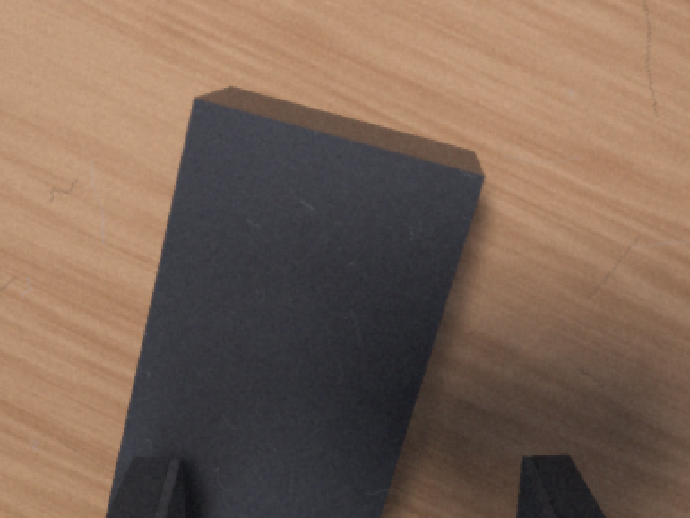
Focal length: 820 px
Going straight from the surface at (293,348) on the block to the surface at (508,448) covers 0.04 metres.
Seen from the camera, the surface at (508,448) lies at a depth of 0.13 metres.
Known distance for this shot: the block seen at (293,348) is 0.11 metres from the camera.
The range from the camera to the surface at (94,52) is 0.12 metres.
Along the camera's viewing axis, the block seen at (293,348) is 0.11 metres out.
